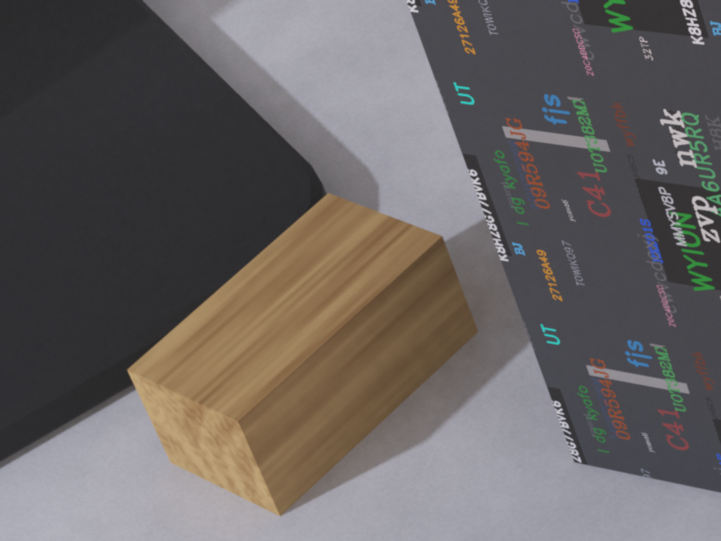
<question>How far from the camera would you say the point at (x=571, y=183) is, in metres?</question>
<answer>0.521m</answer>
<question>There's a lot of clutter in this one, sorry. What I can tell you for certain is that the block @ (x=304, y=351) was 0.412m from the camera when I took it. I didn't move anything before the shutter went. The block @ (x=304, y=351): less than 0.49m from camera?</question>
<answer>Yes</answer>
